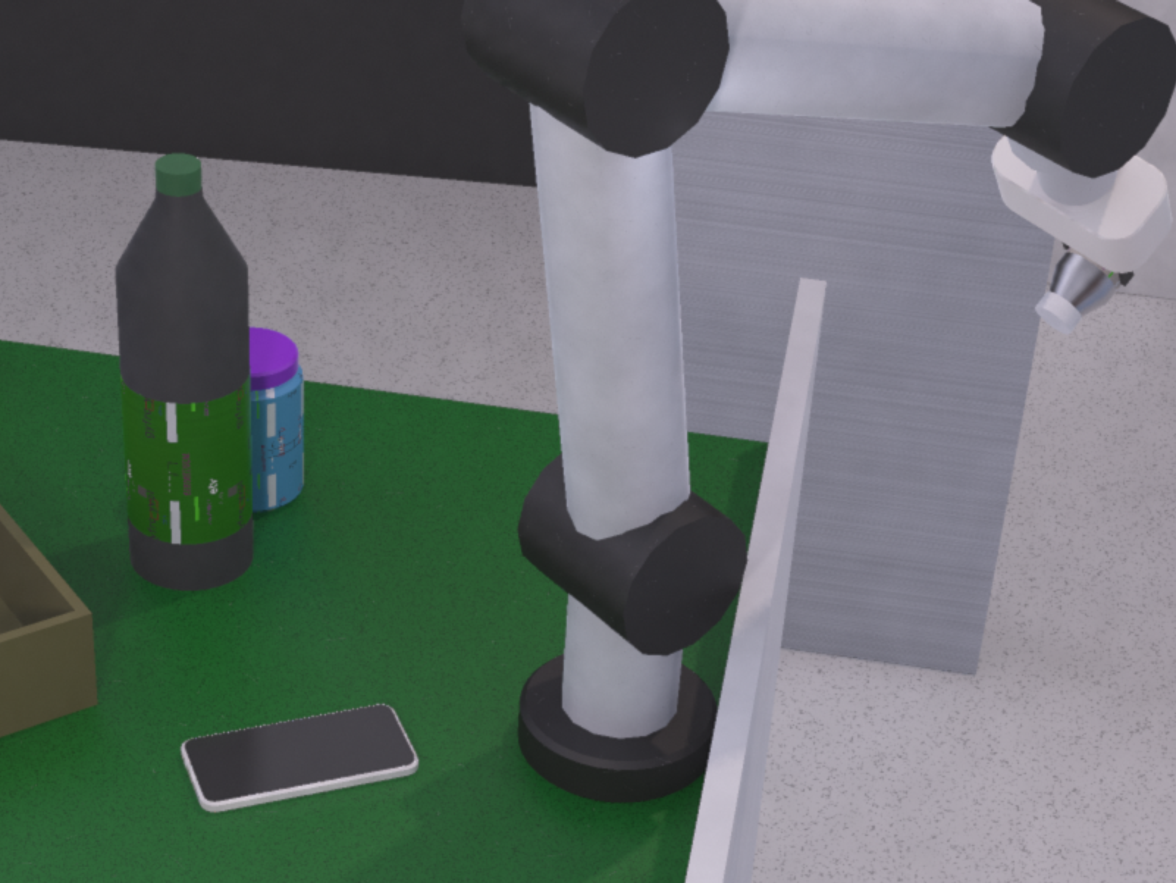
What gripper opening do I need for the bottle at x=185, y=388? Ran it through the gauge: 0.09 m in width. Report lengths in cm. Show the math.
Actual size: about 9.0 cm, as given
There's nothing to calculate: the width is 9.0 cm.
